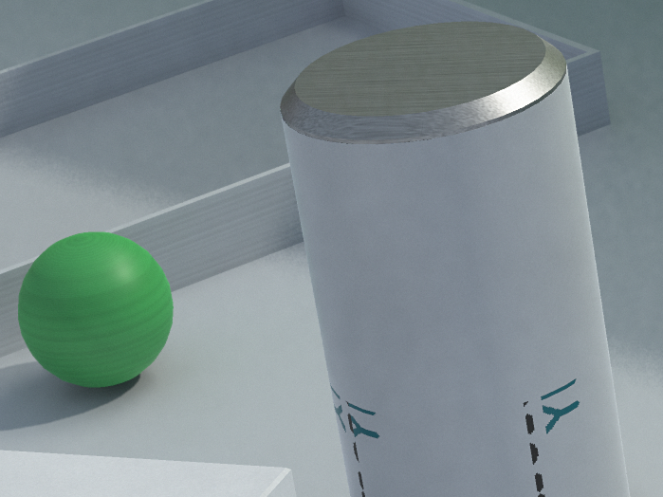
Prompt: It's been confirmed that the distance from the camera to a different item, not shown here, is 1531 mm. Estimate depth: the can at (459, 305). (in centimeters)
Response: 77.3cm

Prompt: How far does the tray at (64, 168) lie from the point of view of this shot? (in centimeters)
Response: 110.4cm

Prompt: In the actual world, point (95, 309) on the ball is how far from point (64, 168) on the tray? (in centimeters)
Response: 18.5cm

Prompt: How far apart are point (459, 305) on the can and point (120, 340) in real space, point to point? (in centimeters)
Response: 17.8cm

